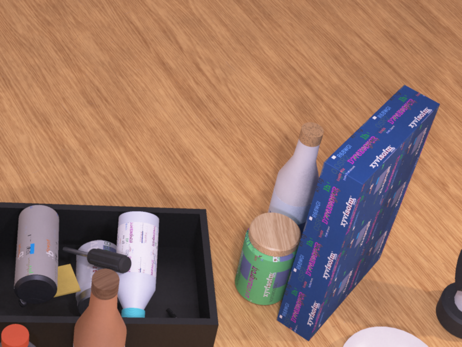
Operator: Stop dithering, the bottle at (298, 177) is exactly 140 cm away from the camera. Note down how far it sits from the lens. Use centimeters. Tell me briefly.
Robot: Depth: 140 centimeters.
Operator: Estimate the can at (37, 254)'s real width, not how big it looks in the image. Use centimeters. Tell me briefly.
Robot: 5.4 centimeters wide.
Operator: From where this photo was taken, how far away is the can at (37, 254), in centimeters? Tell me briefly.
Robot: The camera is 130.4 centimeters from the can at (37, 254).
